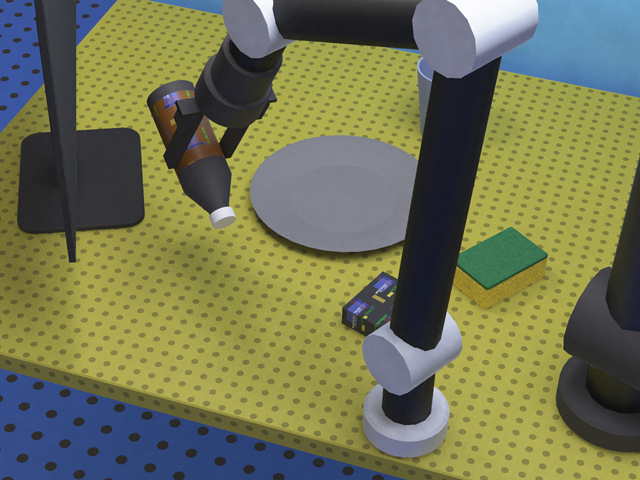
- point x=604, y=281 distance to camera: 148 cm
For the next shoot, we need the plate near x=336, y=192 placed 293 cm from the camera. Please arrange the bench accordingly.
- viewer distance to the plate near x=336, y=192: 187 cm
